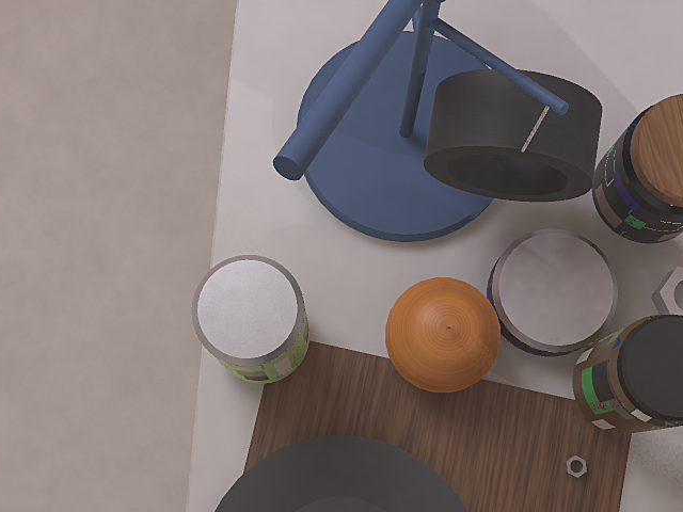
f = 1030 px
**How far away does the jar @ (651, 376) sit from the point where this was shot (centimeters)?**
58.7

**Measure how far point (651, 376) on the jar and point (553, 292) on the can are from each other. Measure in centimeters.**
11.7

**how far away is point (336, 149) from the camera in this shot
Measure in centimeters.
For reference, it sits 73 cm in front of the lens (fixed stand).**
73

